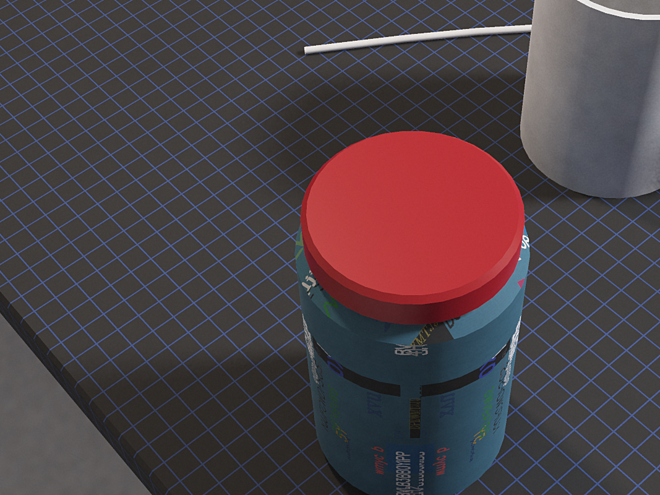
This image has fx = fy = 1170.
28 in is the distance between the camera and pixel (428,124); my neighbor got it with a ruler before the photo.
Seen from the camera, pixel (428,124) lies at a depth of 28 in.
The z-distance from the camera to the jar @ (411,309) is 17 in.
